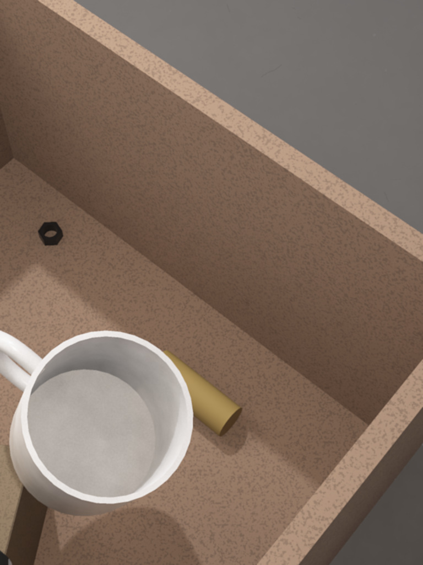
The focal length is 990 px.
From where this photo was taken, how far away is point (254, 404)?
69.4 cm
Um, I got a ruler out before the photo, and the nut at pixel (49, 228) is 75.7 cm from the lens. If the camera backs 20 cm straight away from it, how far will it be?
95.7 cm
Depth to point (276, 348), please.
70.4 cm
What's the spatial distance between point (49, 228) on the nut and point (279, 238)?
23.8 cm
